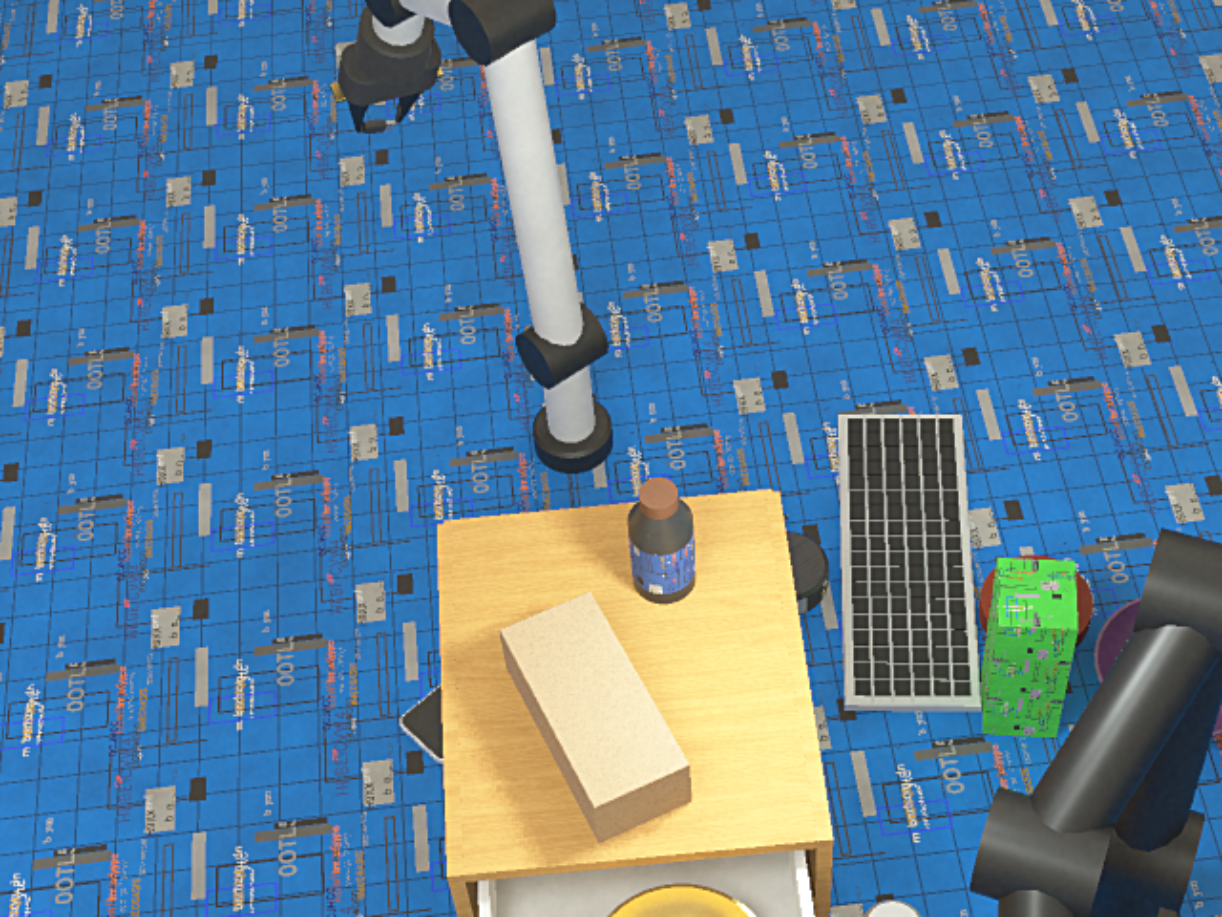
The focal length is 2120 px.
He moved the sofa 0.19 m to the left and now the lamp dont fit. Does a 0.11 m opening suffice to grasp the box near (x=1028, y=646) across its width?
Yes
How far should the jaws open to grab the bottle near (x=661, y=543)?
0.05 m
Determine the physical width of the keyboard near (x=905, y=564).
0.13 m
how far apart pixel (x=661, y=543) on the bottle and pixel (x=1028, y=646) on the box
0.44 m
